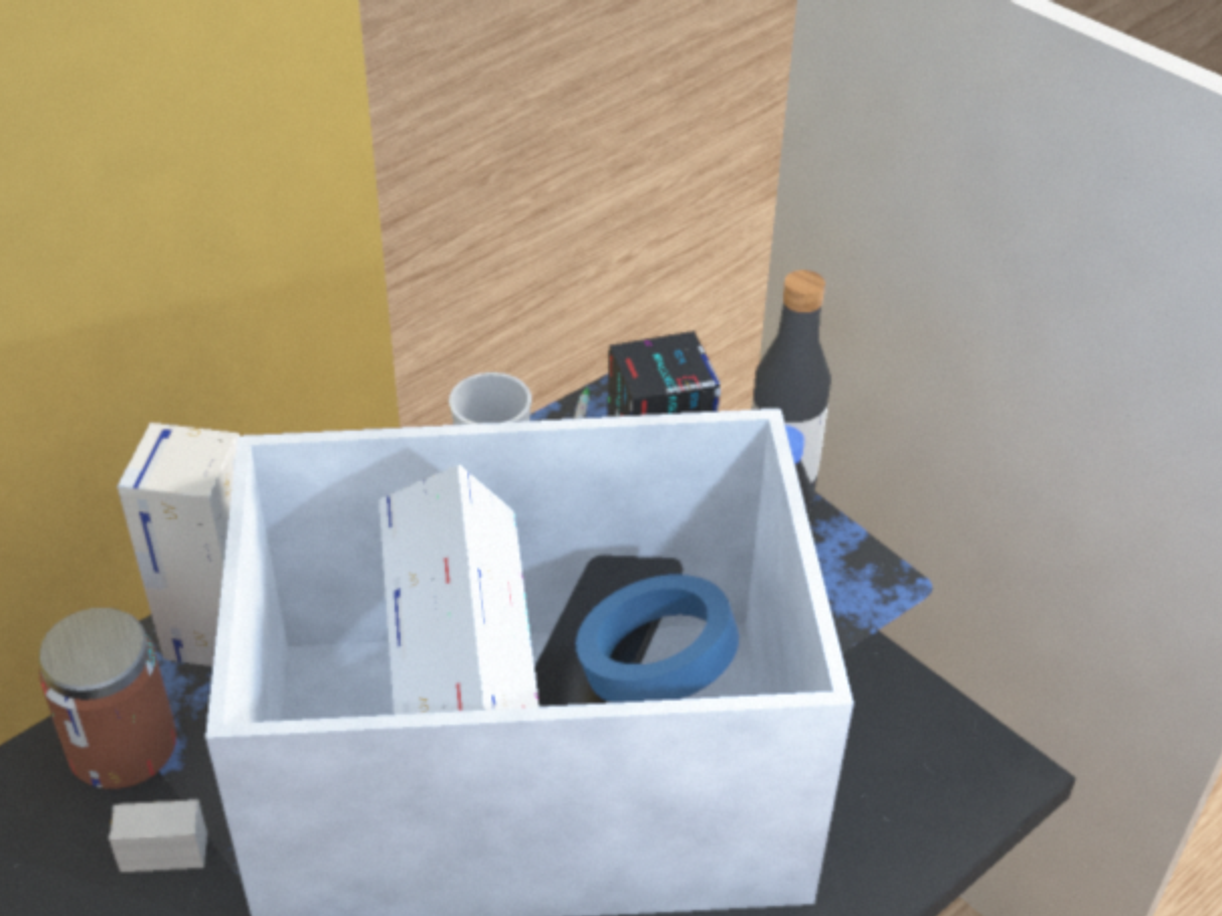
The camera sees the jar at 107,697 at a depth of 44.8 inches.
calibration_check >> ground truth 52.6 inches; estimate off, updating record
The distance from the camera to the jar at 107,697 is 52.6 inches.
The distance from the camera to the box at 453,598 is 48.8 inches.
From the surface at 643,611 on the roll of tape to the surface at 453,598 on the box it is 6.7 inches.
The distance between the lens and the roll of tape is 52 inches.
